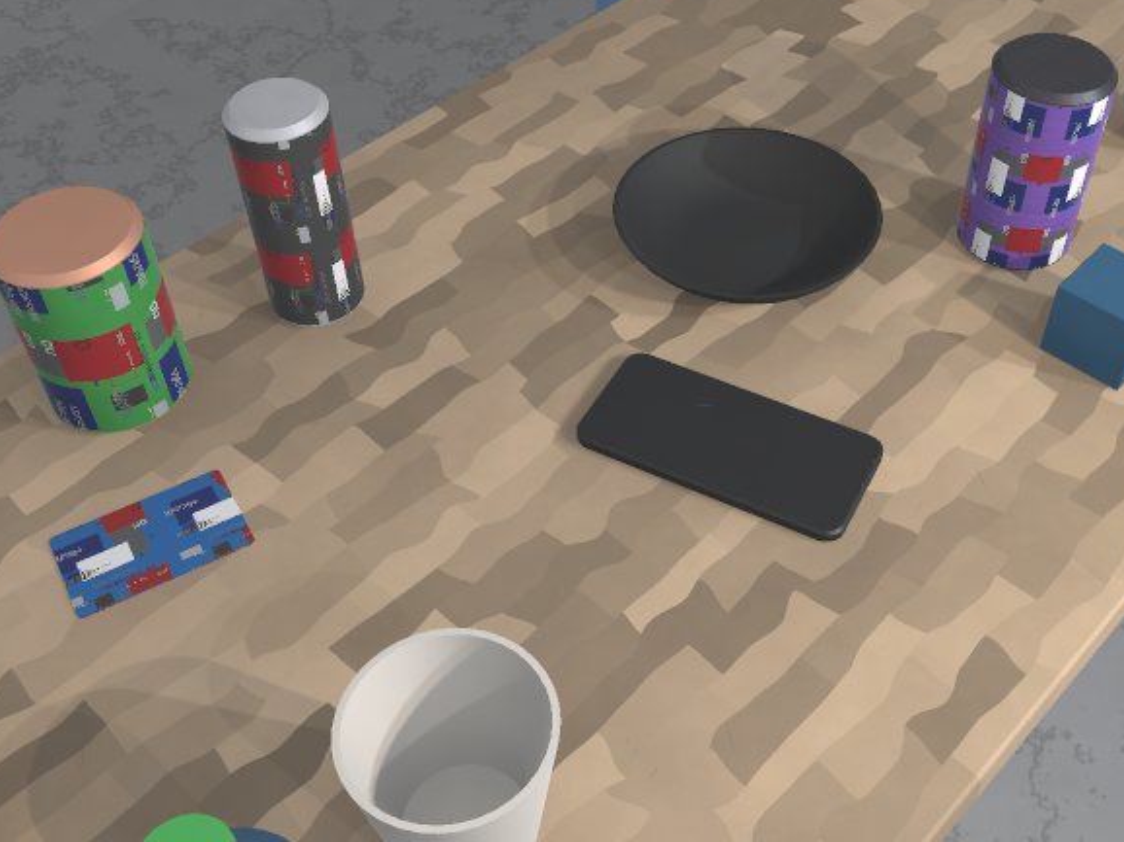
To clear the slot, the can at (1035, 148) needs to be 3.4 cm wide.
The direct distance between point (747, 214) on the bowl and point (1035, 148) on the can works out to 17.5 cm.
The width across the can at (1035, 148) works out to 6.3 cm.
